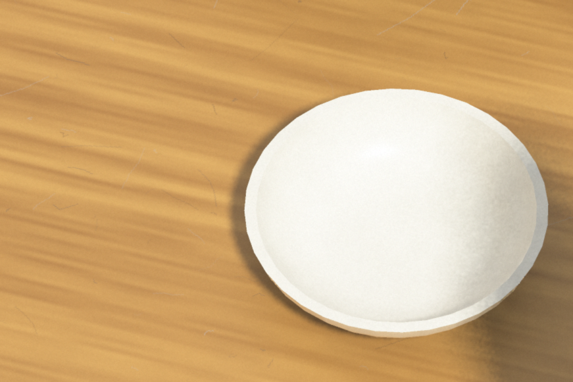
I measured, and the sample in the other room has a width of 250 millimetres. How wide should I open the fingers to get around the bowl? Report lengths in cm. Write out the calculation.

Depth ≈ 86.7 cm
Endpoints: (245, 213), (547, 213)
Size in pixels = 547 - 245 = 302 px
Focal length ≈ 3310 px
True size = depth × size in pixels / focal length = 86.7 × 302 / 3310 = 7.9 cm
